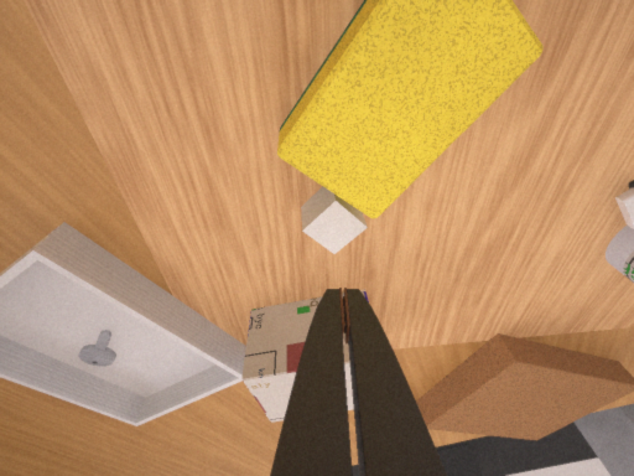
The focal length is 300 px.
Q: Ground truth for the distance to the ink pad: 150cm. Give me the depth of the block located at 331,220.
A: 15.4cm
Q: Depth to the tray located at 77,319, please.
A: 21.7cm
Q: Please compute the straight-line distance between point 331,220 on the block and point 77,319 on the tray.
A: 20.5cm
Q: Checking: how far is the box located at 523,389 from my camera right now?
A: 27.9cm
